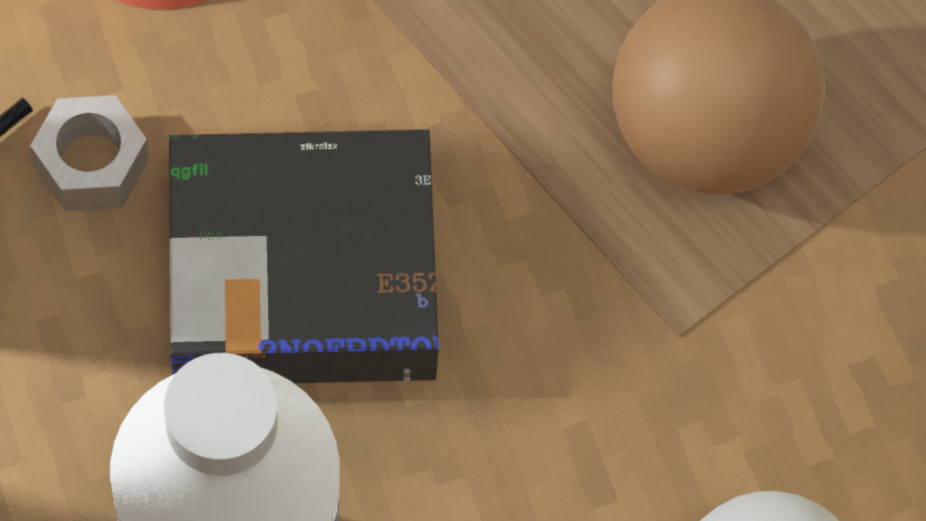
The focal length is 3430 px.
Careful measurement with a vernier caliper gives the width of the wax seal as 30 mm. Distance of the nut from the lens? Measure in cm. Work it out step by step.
Physical span ≈ 3.7 cm
Opposite edges: (32, 156), (147, 149)
Span in pixels = √((147 − 32)² + (156 − 149)²) = 115 px
Distance from the camera = focal length × physical span ÷ span in pixels = 3430 × 3.7 ÷ 115 = 110.4 cm
